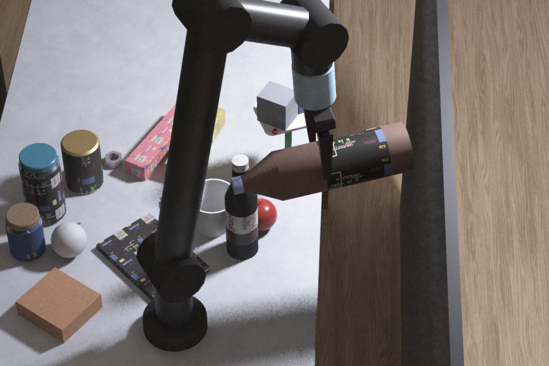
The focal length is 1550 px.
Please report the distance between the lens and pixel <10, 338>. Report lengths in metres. 2.76 m
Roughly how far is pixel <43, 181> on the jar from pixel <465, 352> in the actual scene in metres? 1.38 m
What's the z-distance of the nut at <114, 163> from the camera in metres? 3.05 m
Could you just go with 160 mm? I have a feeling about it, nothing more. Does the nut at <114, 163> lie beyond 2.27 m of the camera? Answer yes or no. Yes
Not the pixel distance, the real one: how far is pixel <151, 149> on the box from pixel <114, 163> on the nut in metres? 0.08 m
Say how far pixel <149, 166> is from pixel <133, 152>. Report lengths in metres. 0.04 m
